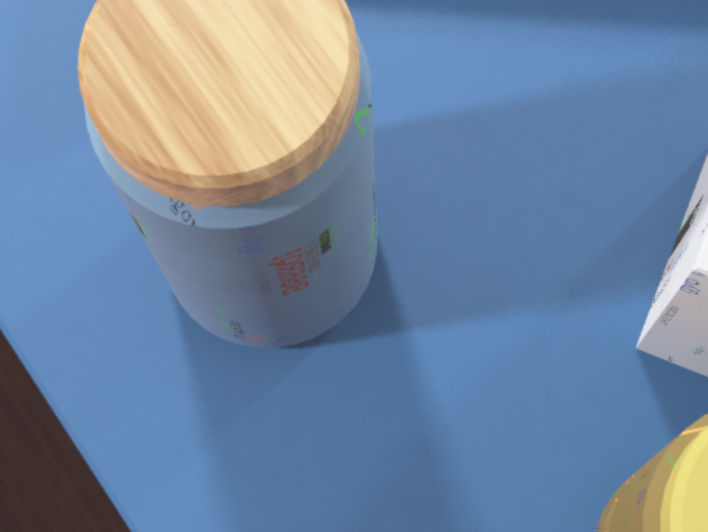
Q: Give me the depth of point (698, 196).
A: 38.6 cm.
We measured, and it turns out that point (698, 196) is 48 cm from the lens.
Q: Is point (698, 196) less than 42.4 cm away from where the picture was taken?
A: No.
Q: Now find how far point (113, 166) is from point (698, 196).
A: 22 cm.
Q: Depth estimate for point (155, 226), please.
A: 37.9 cm.
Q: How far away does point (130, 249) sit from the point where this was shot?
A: 51.1 cm.
